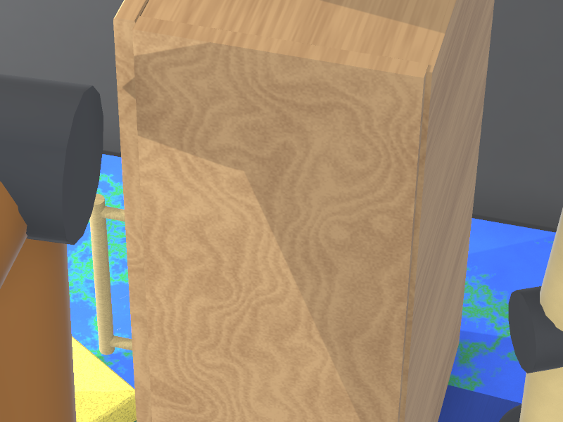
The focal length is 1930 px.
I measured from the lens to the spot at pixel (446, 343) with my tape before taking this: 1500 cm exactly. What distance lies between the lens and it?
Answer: That 1500 cm doesn't fit this picture. I'd estimate 1517mm.
